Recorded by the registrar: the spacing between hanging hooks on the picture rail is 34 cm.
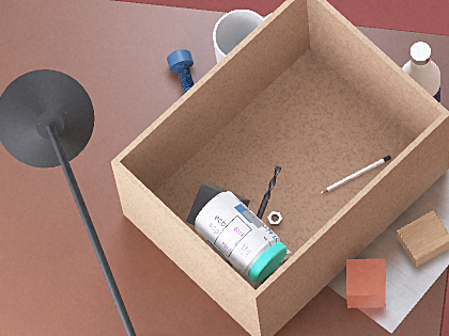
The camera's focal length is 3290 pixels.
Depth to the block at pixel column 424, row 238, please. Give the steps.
Actual span ≈ 6.8 cm
Edges: (405, 249), (444, 227)
Apparent span = √((444 - 405)² + (249 - 227)²) = 45 px
Distance from the camera = focal length · actual span / apparent span = 3290 · 6.8 / 45 = 497.2 cm
